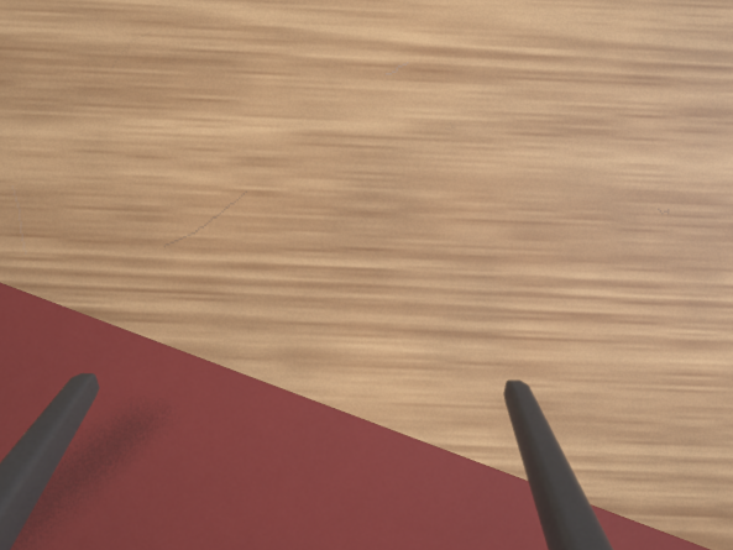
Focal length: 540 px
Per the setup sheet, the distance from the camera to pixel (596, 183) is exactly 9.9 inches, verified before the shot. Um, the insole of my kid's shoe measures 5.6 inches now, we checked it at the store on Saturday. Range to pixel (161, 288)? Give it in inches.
Approximately 9.6 inches.

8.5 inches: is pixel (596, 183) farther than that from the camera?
Yes.

